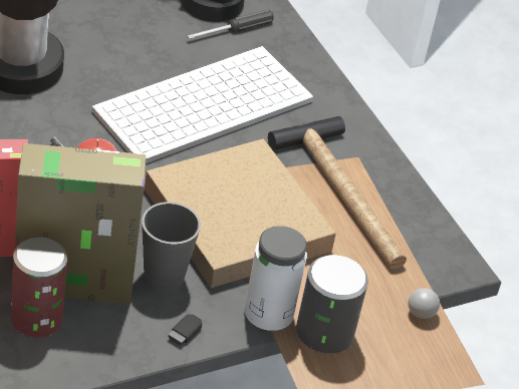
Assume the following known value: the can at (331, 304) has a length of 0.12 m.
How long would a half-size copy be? It works out to 0.06 m.
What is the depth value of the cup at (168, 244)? The cup at (168, 244) is at a depth of 2.02 m.
